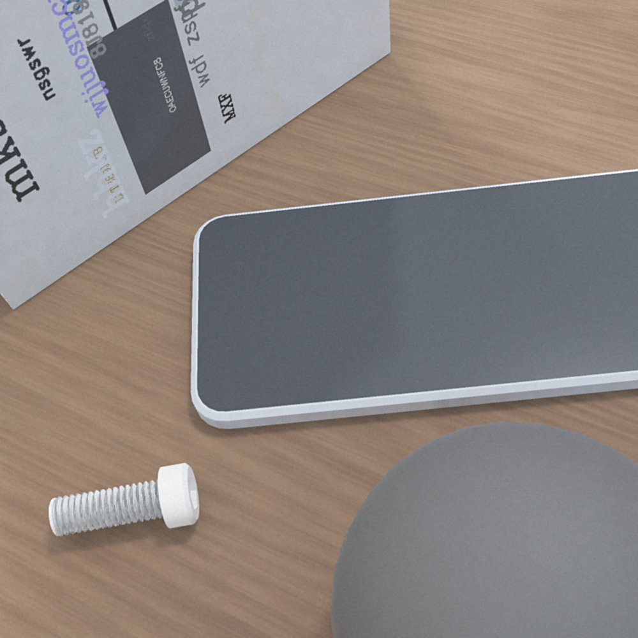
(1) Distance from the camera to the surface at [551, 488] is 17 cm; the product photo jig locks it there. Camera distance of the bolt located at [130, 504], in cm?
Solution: 25.2 cm.
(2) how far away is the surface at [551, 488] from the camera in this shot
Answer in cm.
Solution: 17 cm.
